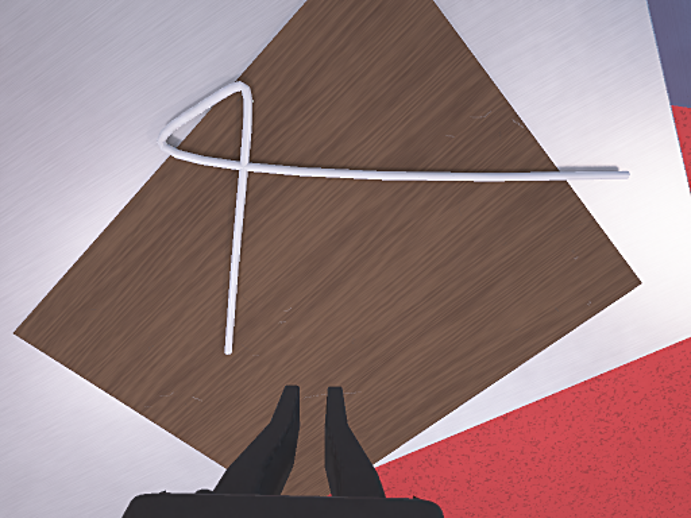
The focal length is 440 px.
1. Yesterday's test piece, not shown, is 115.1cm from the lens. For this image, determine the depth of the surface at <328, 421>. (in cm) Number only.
13
